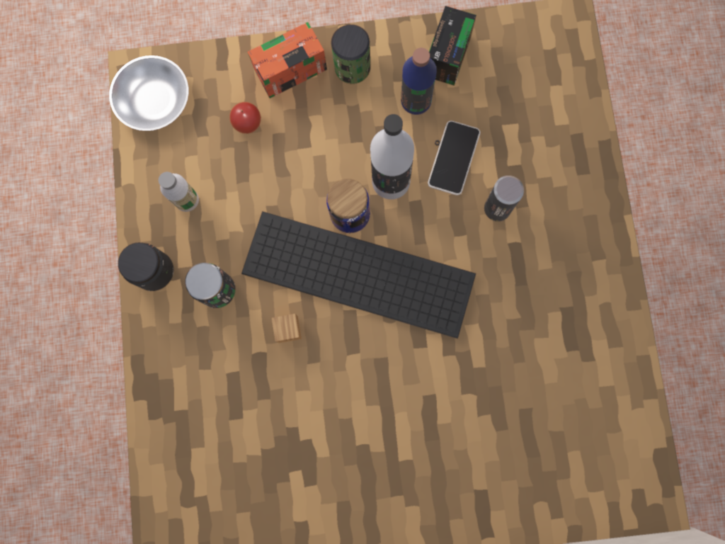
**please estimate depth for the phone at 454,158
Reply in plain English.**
The depth of the phone at 454,158 is 1.4 m.

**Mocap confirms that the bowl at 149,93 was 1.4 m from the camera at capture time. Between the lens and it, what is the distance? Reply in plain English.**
The depth at the bowl at 149,93 is 1.4 m.

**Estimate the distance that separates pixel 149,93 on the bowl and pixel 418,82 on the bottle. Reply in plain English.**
From pixel 149,93 on the bowl to pixel 418,82 on the bottle it is 0.54 m.

